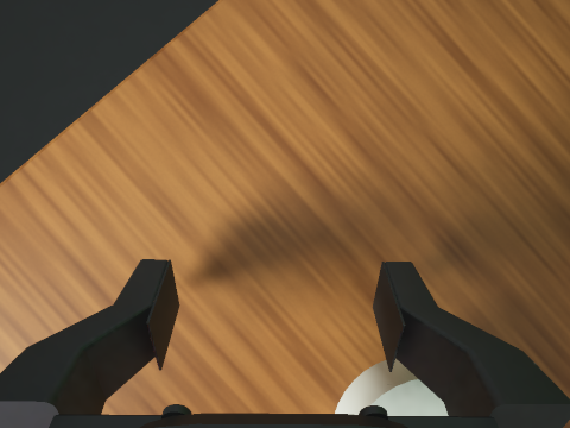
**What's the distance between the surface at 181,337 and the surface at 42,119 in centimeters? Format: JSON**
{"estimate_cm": 112.8}

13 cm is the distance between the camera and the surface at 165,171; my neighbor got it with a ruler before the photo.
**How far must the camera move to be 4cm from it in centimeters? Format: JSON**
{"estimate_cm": 9}

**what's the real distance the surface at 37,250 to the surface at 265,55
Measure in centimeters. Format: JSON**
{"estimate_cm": 10.1}

